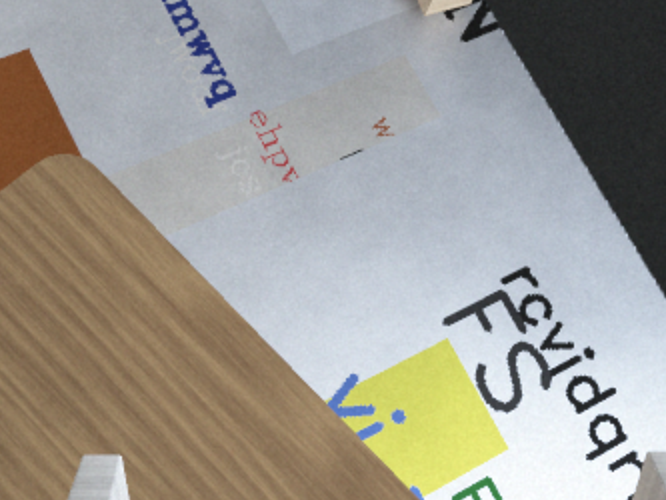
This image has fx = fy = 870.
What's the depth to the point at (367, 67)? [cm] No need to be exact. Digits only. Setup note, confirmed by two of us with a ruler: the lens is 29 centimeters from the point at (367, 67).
29

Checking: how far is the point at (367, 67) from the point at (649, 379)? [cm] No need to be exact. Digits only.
13

